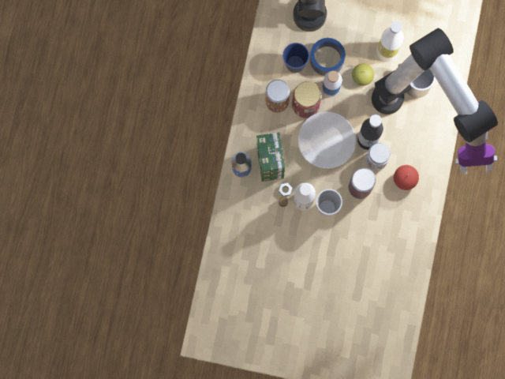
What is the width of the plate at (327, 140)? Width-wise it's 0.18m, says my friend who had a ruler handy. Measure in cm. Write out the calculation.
Real size ≈ 18.0 cm, as given
There's nothing to calculate: the width is 18.0 cm.
